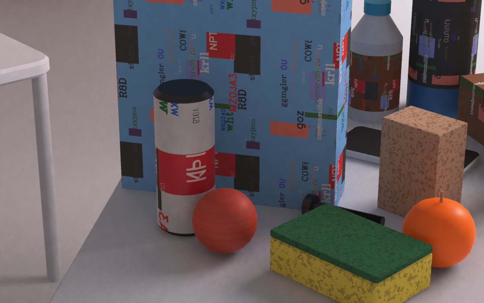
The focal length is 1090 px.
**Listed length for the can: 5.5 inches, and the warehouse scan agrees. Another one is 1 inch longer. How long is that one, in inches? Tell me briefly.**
That comes to 6.5 inches.

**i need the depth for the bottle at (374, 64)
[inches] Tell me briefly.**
The depth is 47.2 inches.

